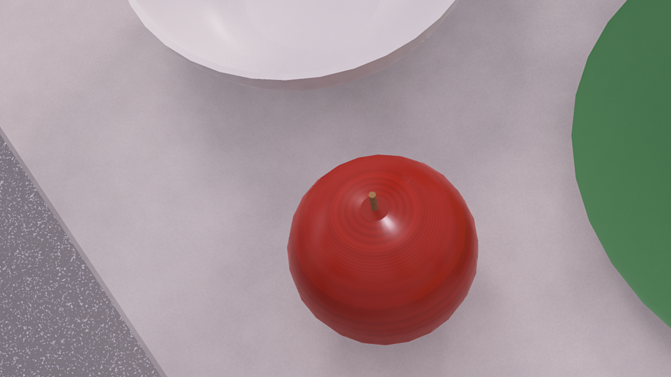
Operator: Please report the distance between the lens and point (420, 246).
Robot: 17.2 in
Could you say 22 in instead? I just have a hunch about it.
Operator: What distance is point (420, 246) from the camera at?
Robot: 17.2 in
